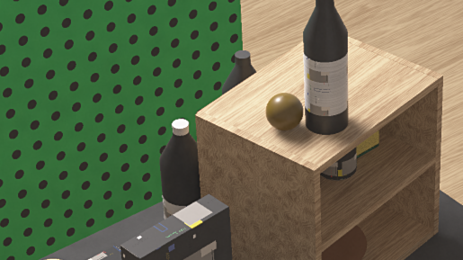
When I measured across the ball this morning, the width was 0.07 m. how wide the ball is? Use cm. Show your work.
Real size = 7.0 cm (as stated)
No estimate is needed, so the answer is 7.0 cm.
